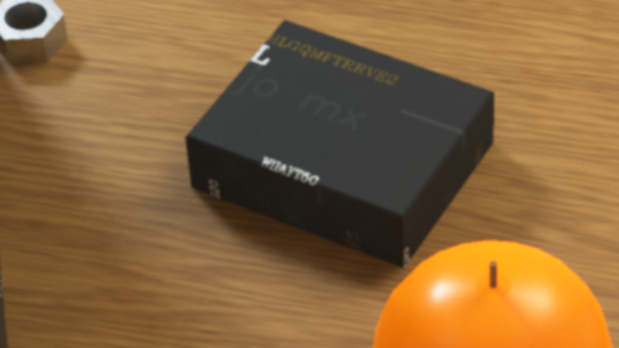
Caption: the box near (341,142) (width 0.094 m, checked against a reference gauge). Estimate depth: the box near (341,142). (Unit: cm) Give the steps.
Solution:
Actual size = 9.4 cm (from the question)
Opposite edges: (222, 94), (462, 185)
Size in the image = sqrt((462 - 222)**2 + (185 - 94)**2) = 257 px
Focal length ~ 2320 px
Depth = focal length * actual size / size in the image = 2320 * 9.4 / 257 = 84.9 cm
